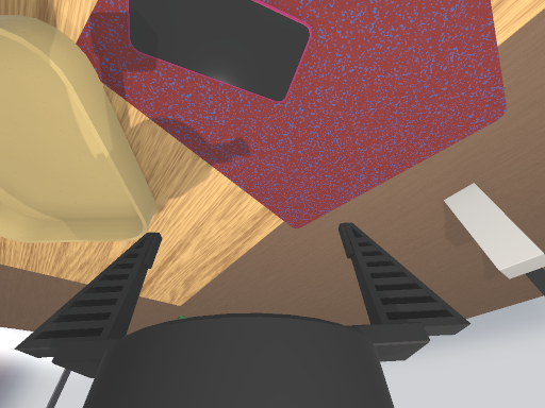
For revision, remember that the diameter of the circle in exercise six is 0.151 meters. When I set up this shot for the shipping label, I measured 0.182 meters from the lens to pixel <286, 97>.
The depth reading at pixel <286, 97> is 0.182 meters.
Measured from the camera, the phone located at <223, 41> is 0.155 meters away.
